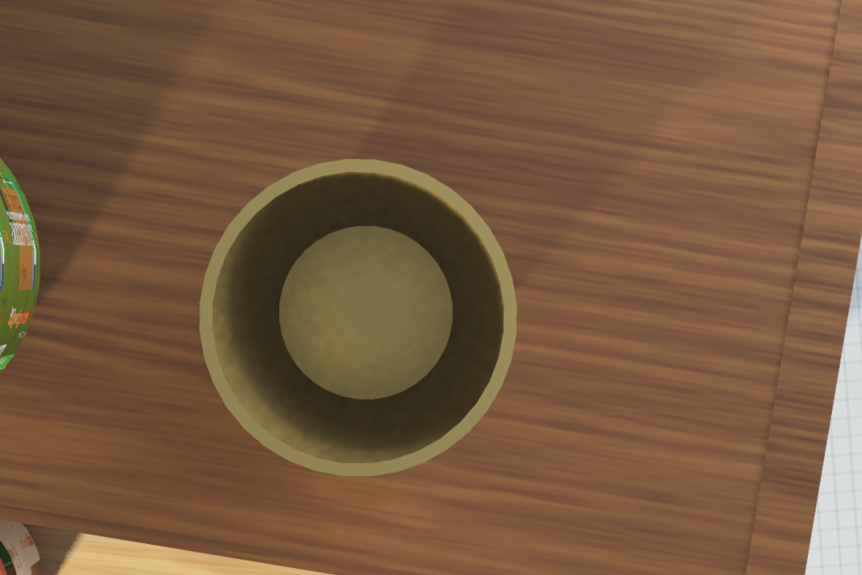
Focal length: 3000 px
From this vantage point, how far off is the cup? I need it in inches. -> 30.9
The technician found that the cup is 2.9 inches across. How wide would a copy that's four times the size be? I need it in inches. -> 11.6
